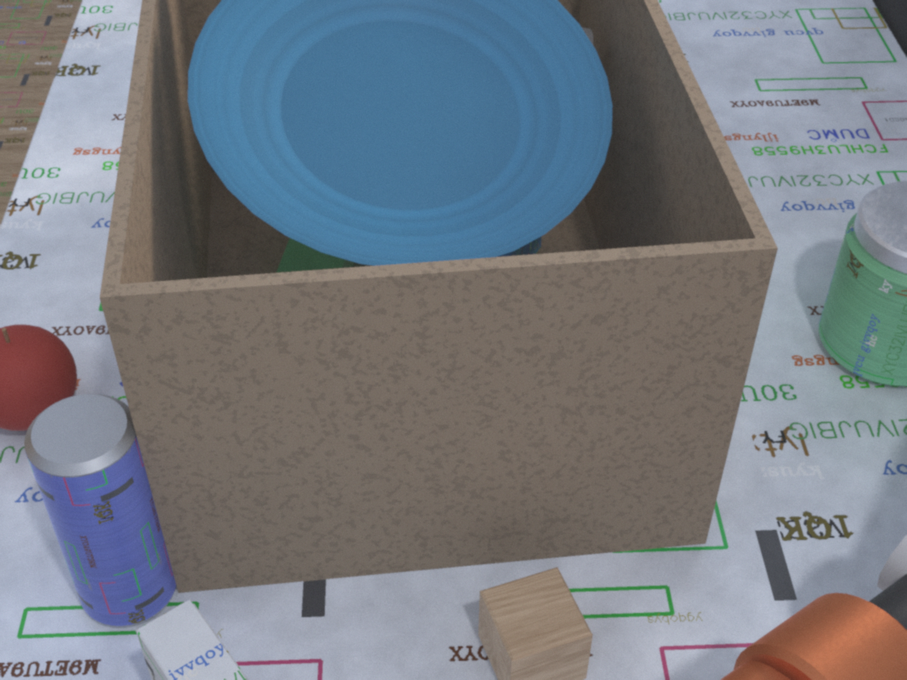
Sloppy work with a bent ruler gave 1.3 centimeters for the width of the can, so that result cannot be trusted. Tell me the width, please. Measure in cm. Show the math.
Distance from the camera ≈ 60.2 cm
Opposite edges: (52, 524), (152, 497)
Size in the image = sqrt((152 - 52)^2 + (524 - 497)^2) = 104 px
Focal length ≈ 1210 px
Actual size = distance from the camera * size in the image / focal length = 60.2 * 104 / 1210 = 5.2 cm
